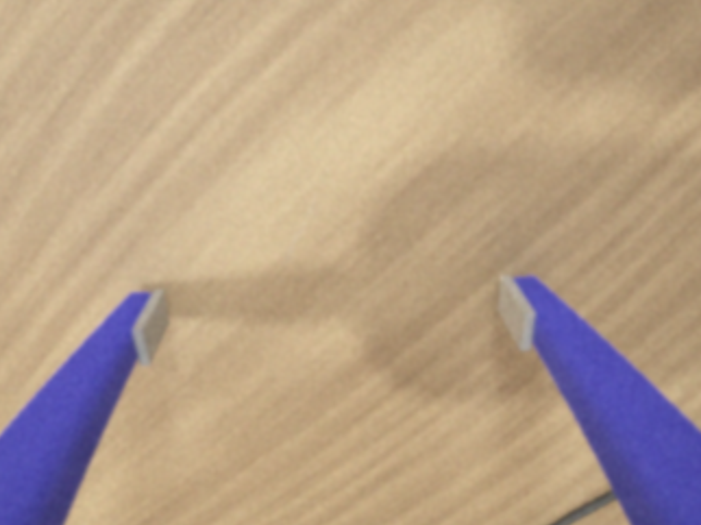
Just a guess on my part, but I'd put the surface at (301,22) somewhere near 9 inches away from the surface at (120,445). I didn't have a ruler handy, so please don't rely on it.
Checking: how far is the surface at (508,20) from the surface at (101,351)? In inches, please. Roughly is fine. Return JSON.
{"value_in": 4}
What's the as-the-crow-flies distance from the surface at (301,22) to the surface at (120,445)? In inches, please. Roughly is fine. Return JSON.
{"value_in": 4}
